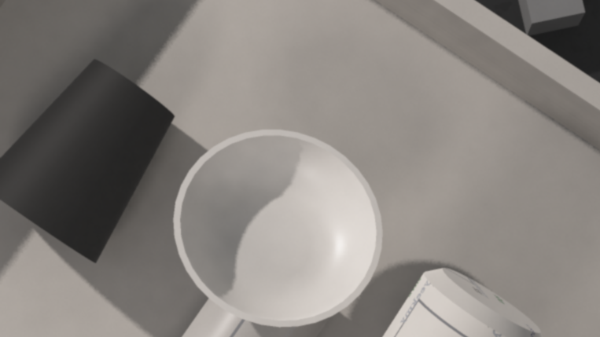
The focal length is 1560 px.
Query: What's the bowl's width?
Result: 9.6 centimeters
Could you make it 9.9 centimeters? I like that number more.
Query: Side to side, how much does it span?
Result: 9.6 centimeters
